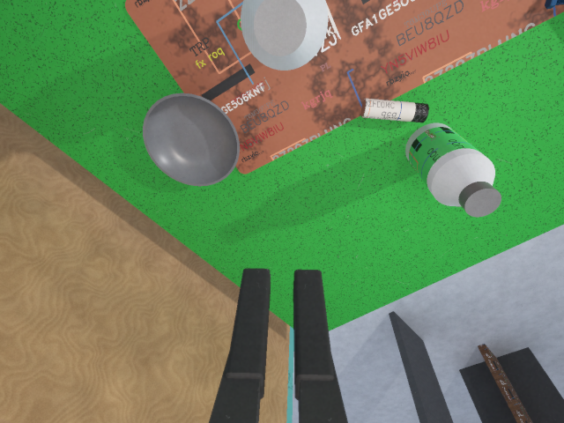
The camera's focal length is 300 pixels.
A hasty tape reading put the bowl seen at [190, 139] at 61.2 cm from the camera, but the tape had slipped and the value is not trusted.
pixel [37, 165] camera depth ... 44 cm
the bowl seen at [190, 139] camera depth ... 38.5 cm
